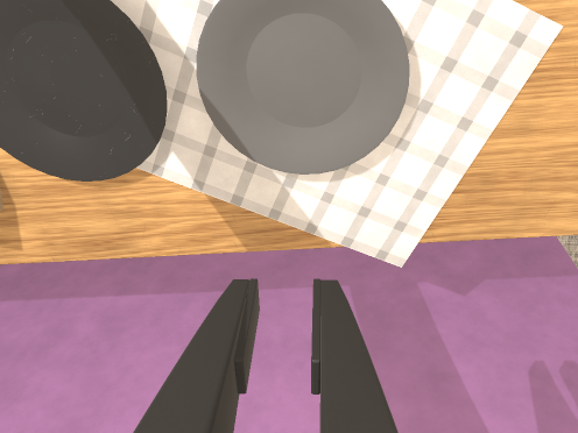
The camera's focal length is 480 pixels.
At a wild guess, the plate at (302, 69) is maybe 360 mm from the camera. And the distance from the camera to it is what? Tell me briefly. Depth: 399 mm.
